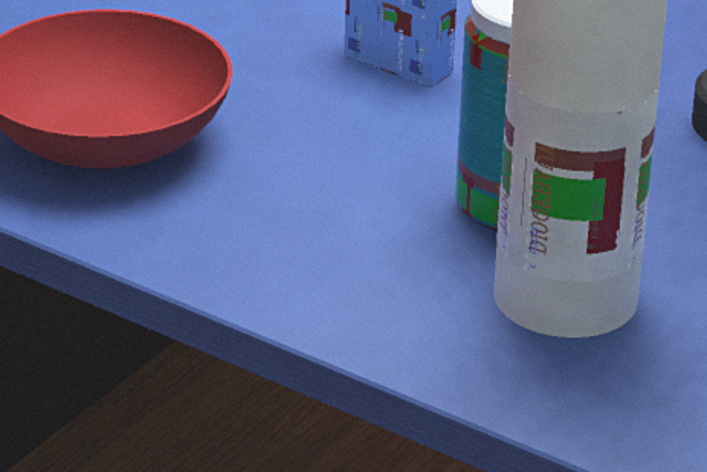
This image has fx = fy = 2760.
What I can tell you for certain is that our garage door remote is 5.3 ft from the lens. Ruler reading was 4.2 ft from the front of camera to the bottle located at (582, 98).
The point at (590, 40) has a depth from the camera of 4.1 ft.
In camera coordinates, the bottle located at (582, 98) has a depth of 4.2 ft.
